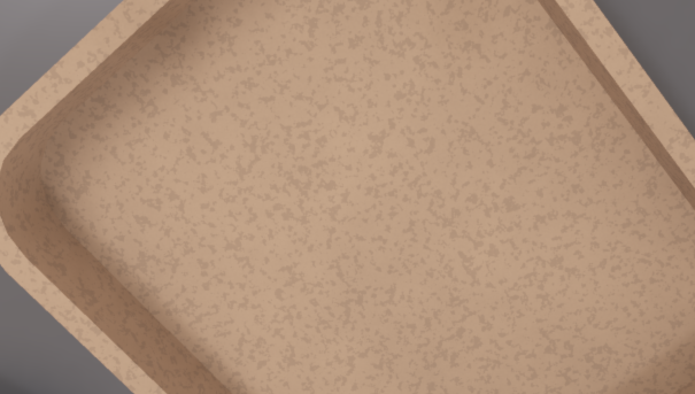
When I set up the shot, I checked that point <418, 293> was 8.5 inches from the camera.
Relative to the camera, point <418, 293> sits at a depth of 8.5 inches.
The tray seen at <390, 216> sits 8.3 inches from the camera.
